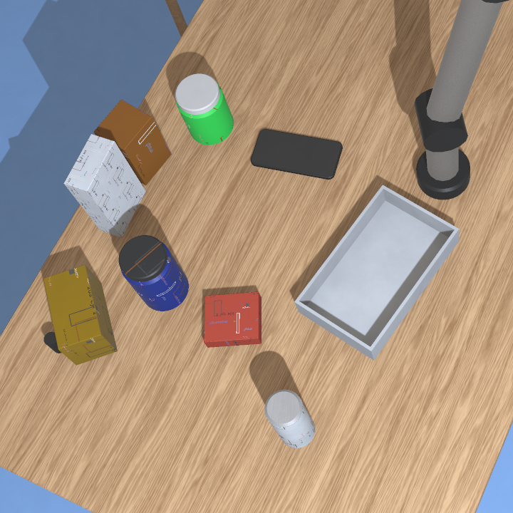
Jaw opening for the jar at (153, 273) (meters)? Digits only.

0.07

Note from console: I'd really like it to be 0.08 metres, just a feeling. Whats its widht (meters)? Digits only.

0.07

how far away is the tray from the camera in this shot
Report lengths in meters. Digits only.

1.61

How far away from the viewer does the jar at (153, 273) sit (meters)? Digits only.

1.5

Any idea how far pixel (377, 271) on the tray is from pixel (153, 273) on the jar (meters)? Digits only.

0.35

